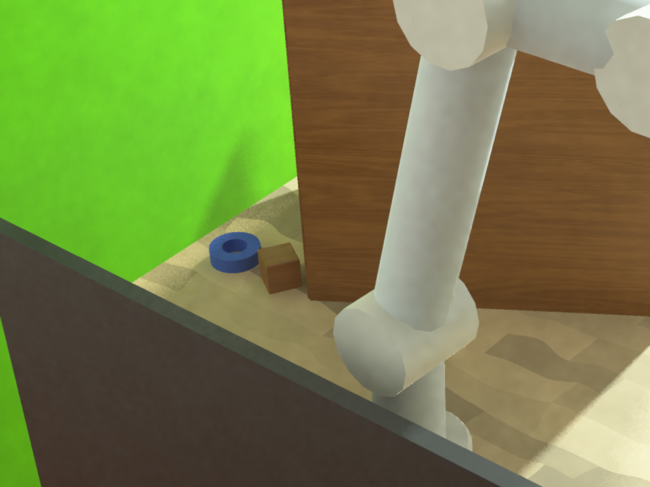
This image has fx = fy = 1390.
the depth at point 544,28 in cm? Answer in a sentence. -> The depth is 101.1 centimetres.
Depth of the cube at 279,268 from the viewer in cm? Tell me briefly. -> 166.5 centimetres.
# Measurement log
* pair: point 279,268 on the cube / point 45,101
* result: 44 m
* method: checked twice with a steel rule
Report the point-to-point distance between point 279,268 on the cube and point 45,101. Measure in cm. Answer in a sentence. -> About 43.7 centimetres, going by the photo. Is 44 m a typo?
